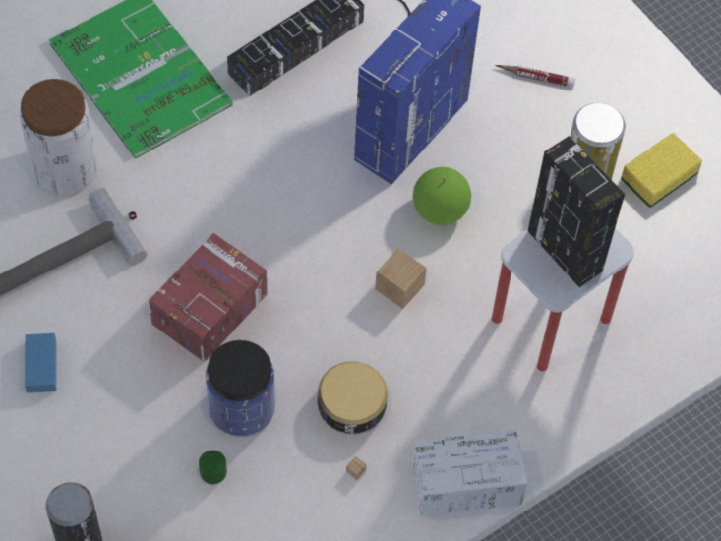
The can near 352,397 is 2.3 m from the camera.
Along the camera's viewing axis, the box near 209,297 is 2.33 m out.
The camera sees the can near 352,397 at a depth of 2.3 m.
